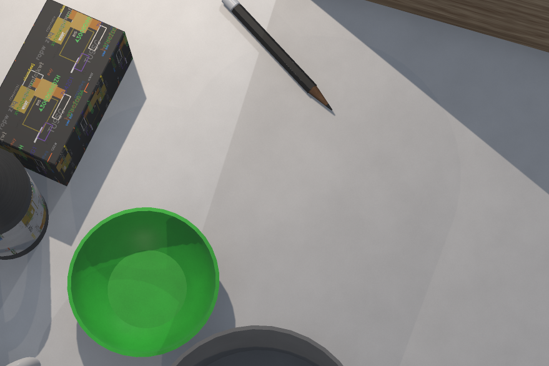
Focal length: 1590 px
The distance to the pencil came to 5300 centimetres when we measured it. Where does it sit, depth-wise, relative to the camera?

About 137 centimetres, going by the photo. Is 5300 centimetres a typo?

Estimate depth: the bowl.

131 centimetres

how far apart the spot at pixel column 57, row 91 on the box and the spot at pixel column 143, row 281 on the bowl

17 centimetres

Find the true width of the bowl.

12 centimetres

